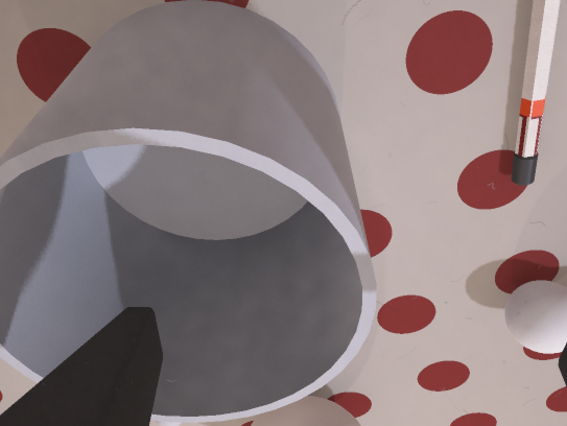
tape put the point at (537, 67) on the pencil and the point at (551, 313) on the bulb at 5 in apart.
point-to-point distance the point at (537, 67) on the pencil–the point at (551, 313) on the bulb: 5 in
